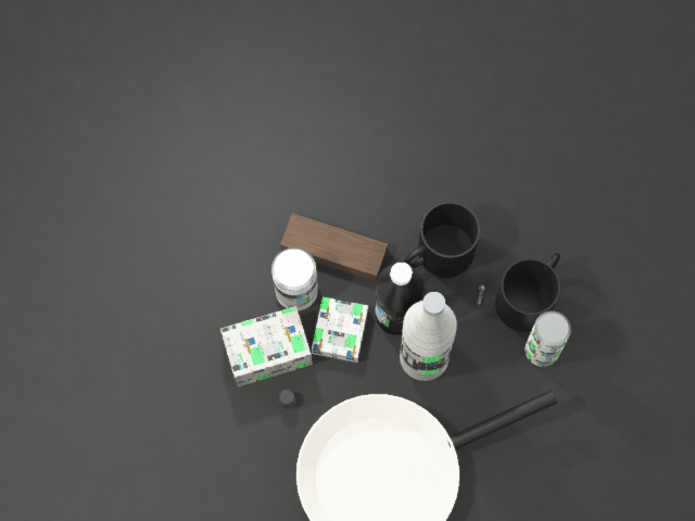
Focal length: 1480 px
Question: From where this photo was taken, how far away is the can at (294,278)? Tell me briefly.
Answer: It's 2.19 m away.

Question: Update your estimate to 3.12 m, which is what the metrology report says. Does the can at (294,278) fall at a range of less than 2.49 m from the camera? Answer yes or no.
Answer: No

